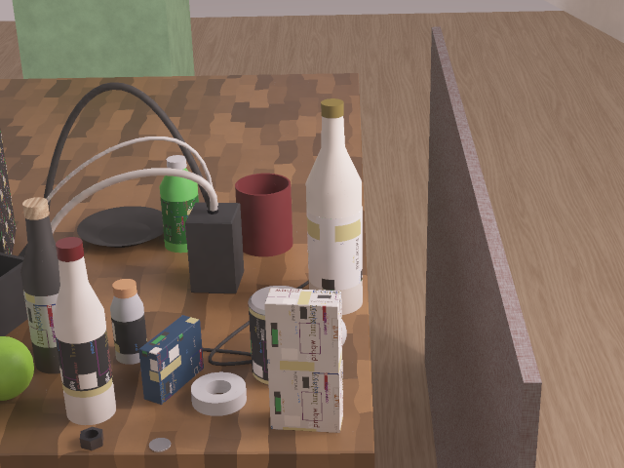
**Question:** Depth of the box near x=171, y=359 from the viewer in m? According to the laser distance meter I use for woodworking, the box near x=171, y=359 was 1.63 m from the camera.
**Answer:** It's 1.63 m away.

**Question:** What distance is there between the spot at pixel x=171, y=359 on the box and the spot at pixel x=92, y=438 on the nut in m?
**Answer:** It comes to 0.17 m.

